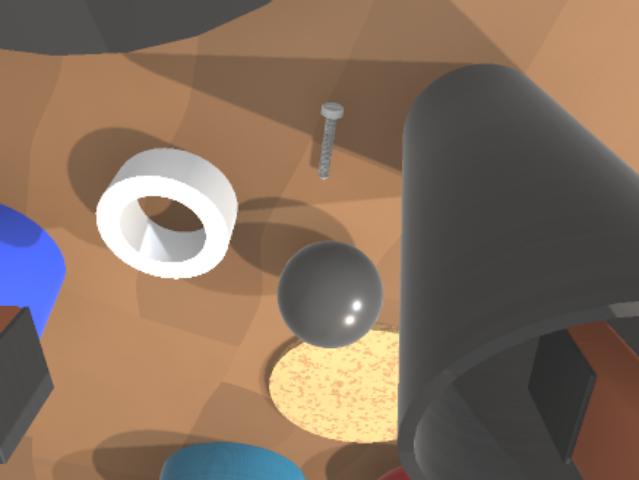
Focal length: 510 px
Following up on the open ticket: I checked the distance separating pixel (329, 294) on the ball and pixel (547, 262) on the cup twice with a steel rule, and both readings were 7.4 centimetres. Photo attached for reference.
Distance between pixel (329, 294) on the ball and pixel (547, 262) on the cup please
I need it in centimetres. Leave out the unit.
7.4

